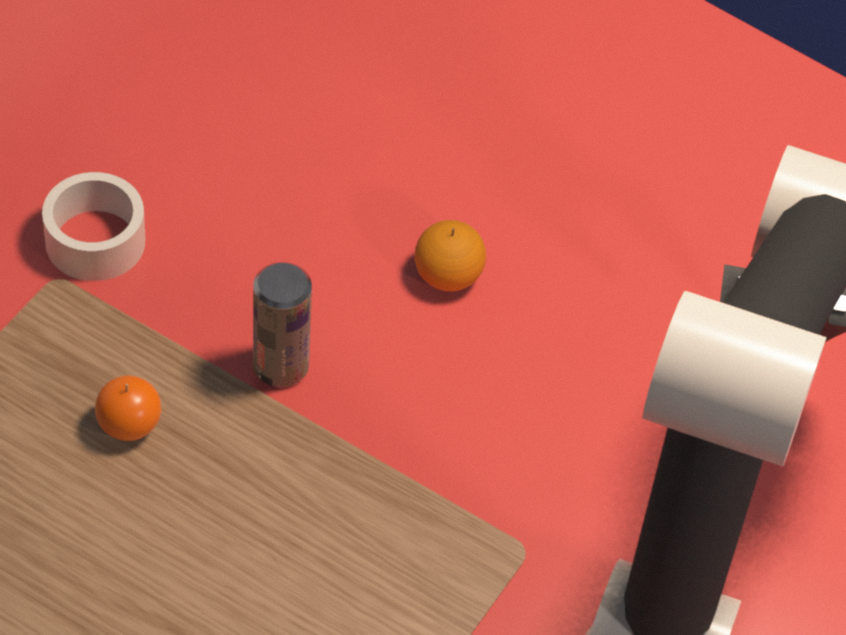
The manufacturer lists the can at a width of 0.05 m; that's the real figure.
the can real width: 0.05 m
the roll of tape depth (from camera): 2.38 m
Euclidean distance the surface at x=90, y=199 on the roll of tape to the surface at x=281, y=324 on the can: 0.28 m
